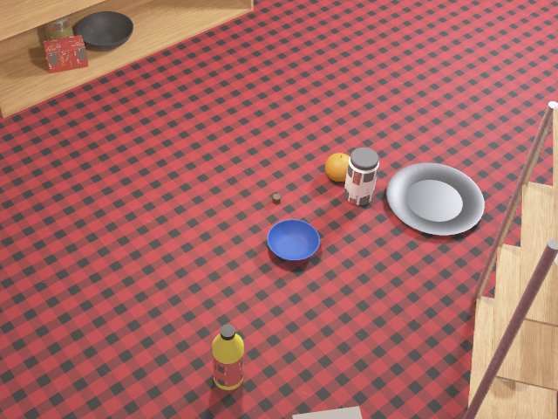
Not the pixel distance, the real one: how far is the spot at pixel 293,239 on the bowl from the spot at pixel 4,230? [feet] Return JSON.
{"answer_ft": 2.4}
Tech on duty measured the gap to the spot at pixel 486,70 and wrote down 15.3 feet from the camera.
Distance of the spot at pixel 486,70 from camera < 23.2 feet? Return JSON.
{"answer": true}
